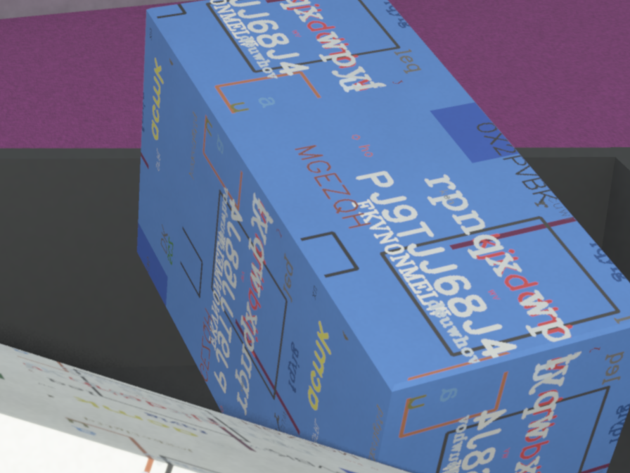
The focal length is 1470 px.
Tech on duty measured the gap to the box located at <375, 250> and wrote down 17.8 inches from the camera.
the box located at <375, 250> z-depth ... 17.8 inches
